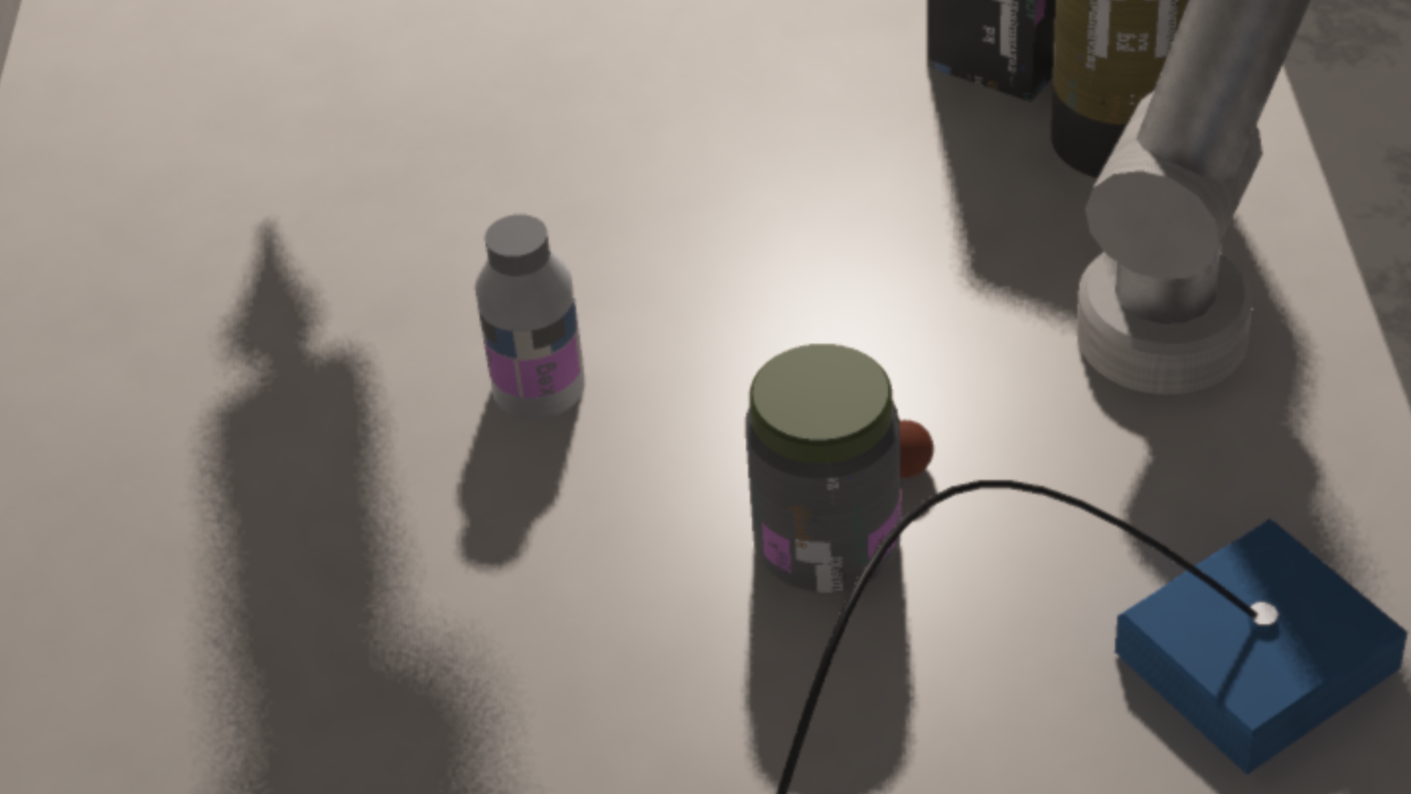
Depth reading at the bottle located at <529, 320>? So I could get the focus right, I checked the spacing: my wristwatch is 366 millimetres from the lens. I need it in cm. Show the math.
Actual size ≈ 4.7 cm
Opposite edges: (480, 323), (575, 310)
Apparent size = √((575 − 480)² + (323 − 310)²) = 96 px
Focal length ≈ 2450 px
Distance = focal length × actual size / apparent size = 2450 × 4.7 / 96 = 119.9 cm
